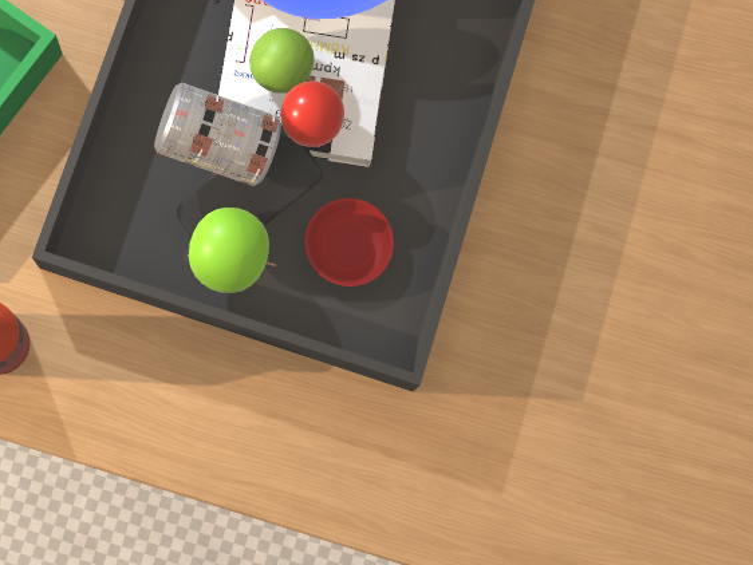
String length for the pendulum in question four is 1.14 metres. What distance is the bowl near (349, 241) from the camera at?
roughly 1.81 metres
